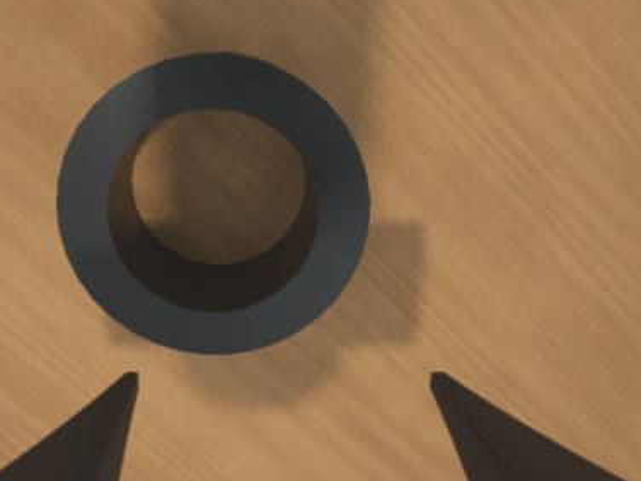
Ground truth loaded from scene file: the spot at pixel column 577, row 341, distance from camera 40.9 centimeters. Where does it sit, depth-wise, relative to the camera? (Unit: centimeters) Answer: 40.9 centimeters
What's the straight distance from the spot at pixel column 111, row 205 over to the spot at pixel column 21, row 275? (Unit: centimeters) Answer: 11.4 centimeters
